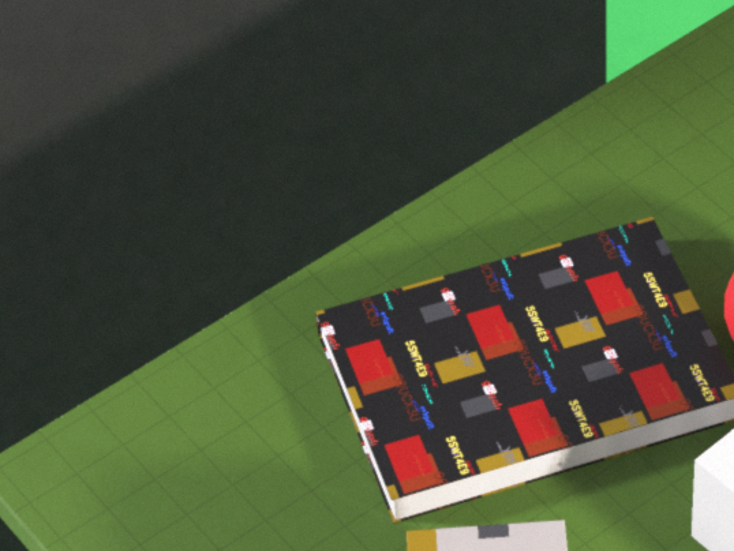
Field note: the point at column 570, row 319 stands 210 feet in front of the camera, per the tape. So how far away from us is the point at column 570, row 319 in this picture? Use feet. About 5.9 feet, going by the photo. Is 210 feet a typo?
